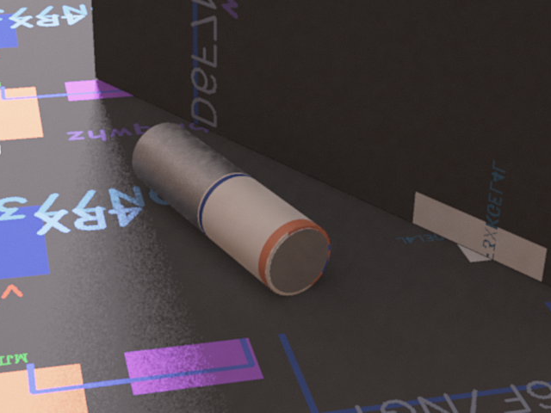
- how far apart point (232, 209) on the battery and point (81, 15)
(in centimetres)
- 18.6 centimeters
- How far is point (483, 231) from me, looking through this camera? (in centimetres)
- 28.7 centimeters
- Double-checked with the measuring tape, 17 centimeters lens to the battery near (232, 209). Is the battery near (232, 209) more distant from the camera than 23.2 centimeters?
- no
